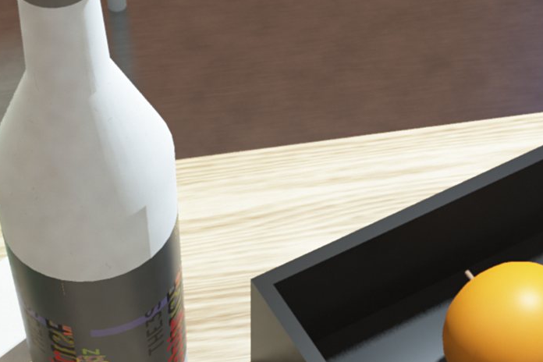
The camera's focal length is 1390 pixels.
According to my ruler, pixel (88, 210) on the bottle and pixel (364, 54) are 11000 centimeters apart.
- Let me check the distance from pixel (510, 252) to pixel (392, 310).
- 7.8 centimeters
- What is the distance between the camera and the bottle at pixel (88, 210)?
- 54.6 centimeters
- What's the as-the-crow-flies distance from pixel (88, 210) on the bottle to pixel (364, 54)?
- About 155.4 centimeters, going by the photo. Is 11000 centimeters a typo?
